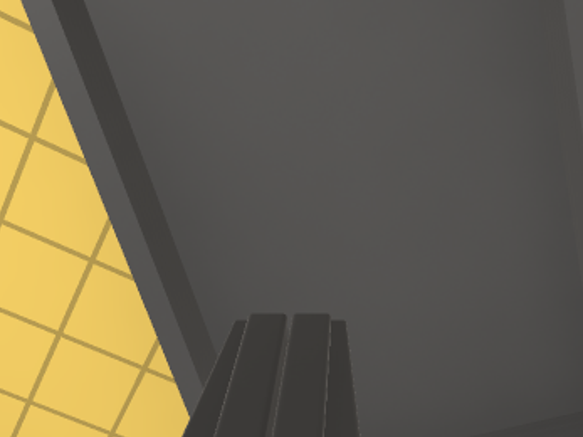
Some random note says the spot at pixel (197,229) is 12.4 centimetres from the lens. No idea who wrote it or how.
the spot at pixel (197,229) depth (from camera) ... 14.8 centimetres.
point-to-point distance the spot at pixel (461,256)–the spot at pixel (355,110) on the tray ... 3.9 centimetres.
